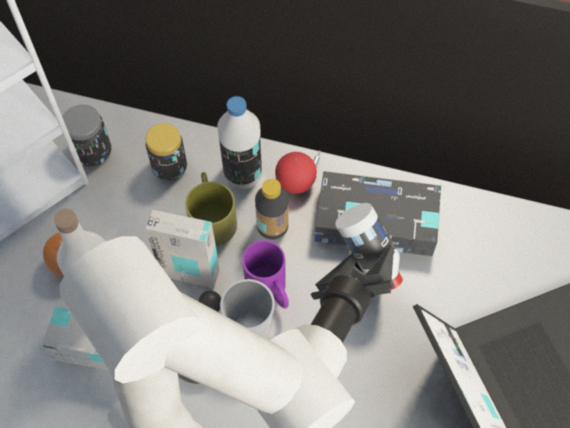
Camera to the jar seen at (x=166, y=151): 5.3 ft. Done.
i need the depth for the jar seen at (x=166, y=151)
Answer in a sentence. The camera is 5.3 ft from the jar seen at (x=166, y=151).
